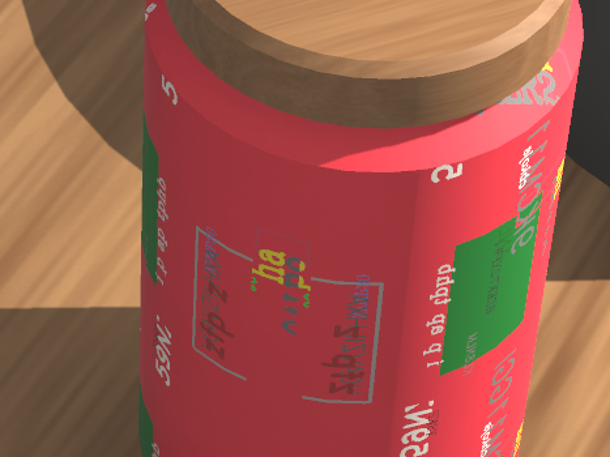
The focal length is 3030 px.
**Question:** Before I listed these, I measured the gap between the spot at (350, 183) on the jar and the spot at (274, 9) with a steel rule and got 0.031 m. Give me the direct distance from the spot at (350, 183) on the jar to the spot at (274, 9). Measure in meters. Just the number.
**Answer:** 0.031

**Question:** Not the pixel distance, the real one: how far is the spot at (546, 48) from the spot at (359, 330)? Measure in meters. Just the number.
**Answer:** 0.06

